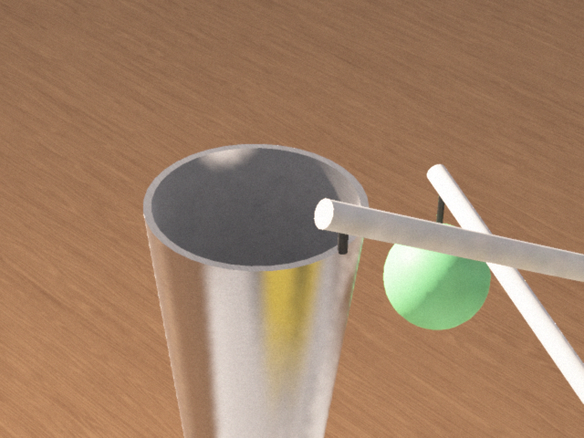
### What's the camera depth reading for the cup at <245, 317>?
Roughly 0.524 m.

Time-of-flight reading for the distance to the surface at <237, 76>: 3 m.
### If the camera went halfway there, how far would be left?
1.5 m.

